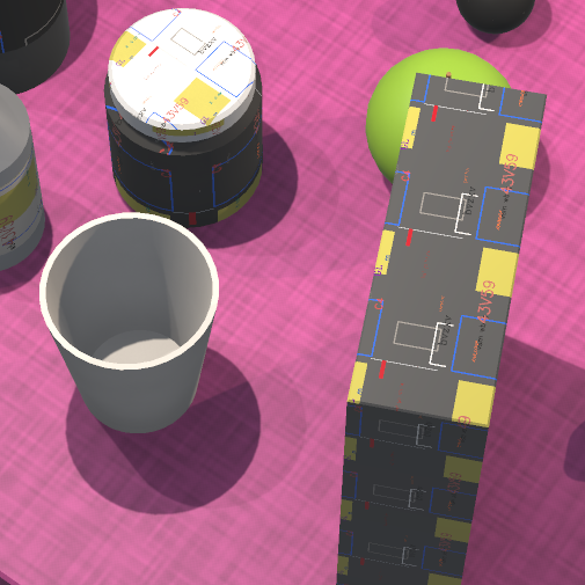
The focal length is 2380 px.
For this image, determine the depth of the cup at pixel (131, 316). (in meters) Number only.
1.177
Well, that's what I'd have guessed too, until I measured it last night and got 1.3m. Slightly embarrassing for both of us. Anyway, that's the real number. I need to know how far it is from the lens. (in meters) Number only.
1.3
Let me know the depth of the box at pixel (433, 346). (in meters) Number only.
1.041
